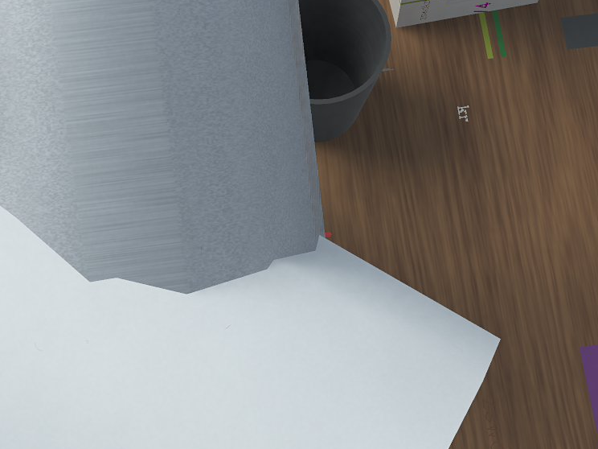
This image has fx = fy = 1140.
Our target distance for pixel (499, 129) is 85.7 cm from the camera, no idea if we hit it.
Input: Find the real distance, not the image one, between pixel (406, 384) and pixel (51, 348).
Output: around 6.2 cm
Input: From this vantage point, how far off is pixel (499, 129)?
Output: around 75.4 cm
